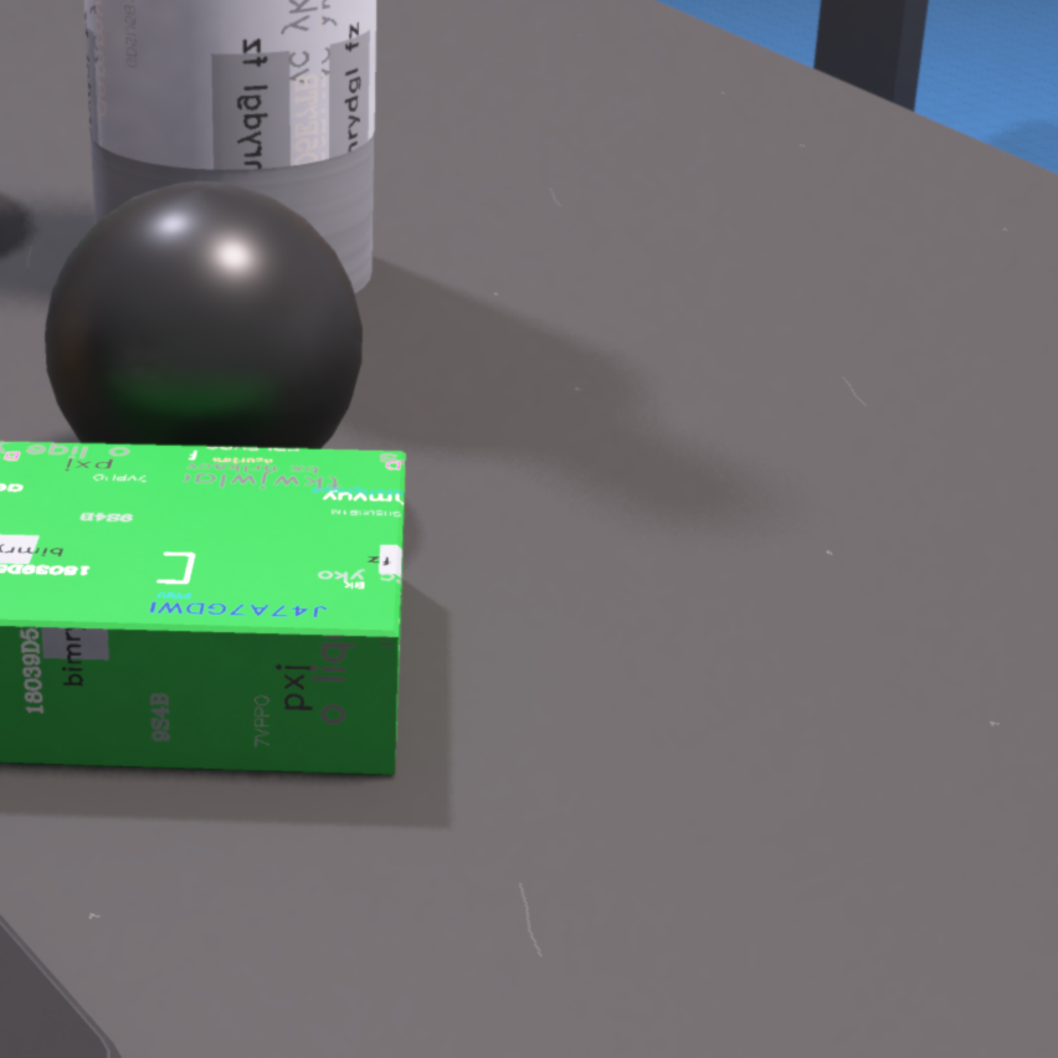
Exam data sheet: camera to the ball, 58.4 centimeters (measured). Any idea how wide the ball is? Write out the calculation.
Distance from the camera = 58.4 cm (given)
Opposite edges: (49, 310), (359, 317)
Size in pixels = sqrt((359 - 49)**2 + (317 - 310)**2) = 310 px
Focal length ~ 2130 px
True size = distance from the camera * size in pixels / focal length = 58.4 * 310 / 2130 = 8.5 cm
